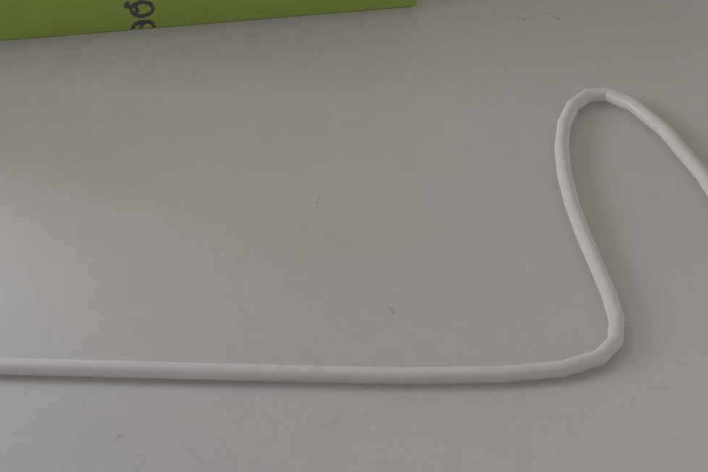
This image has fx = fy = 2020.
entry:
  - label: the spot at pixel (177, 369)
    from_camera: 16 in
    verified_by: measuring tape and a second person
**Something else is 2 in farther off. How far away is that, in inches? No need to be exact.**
18 in

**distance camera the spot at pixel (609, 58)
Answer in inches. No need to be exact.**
about 20 in

